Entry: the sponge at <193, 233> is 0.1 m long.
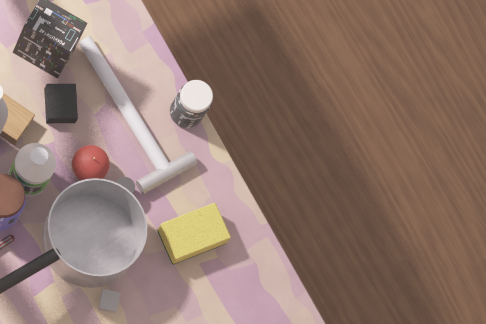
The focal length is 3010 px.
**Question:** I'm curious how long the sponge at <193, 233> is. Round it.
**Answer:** I'll go with the given 0.1 m.

